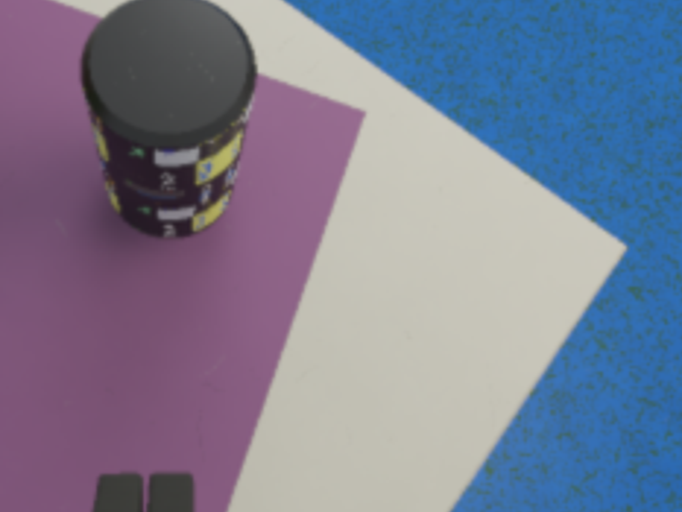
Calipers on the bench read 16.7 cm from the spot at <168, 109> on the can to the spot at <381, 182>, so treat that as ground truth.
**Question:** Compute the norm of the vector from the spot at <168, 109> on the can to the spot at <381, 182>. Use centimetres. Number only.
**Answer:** 16.7

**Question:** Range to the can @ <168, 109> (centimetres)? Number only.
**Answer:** 25.5

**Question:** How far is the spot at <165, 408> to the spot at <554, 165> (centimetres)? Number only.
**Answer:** 119.2

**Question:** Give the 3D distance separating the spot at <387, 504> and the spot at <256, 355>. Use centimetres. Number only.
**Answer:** 8.9

